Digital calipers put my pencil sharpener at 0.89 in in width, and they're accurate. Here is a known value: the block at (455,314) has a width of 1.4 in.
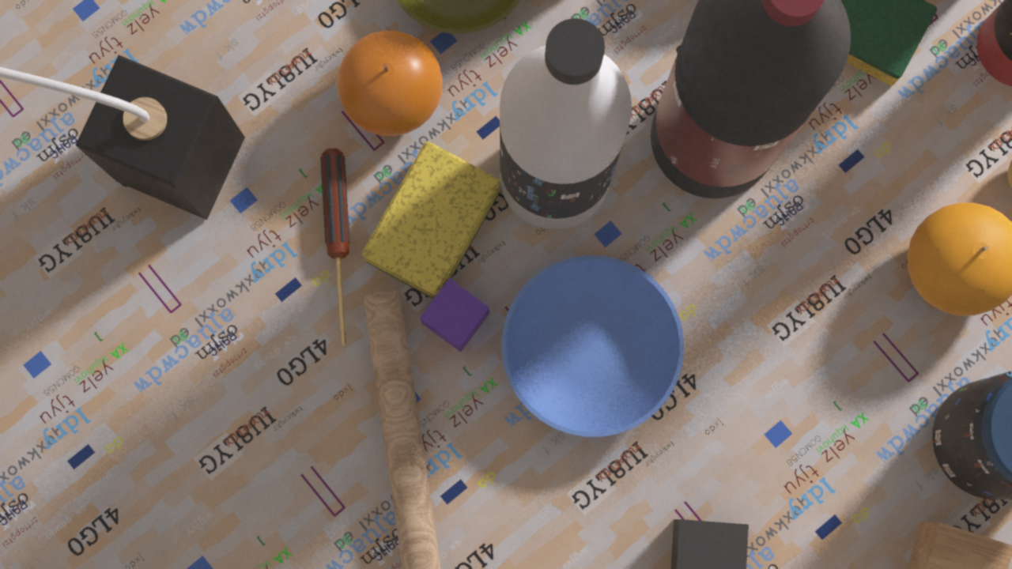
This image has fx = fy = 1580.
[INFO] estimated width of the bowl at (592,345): 4.7 in
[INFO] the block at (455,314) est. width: 1.4 in
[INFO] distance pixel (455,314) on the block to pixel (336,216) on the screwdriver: 4.2 in
